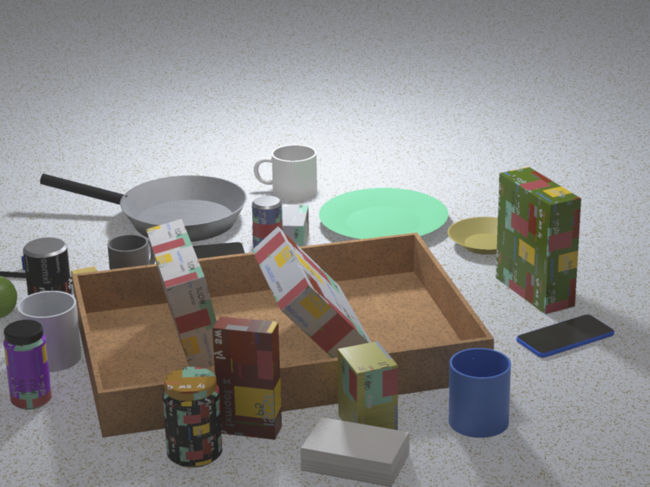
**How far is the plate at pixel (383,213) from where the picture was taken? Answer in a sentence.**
The distance between the lens and the plate at pixel (383,213) is 2.93 metres.

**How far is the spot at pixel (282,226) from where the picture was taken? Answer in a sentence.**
The z-distance from the camera to the spot at pixel (282,226) is 2.68 metres.

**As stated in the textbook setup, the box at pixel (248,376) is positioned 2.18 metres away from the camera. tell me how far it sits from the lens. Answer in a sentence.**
The camera sees the box at pixel (248,376) at a depth of 2.18 metres.

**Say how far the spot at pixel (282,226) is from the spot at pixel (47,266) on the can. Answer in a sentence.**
The straight-line distance between the spot at pixel (47,266) on the can and the spot at pixel (282,226) is 0.41 metres.

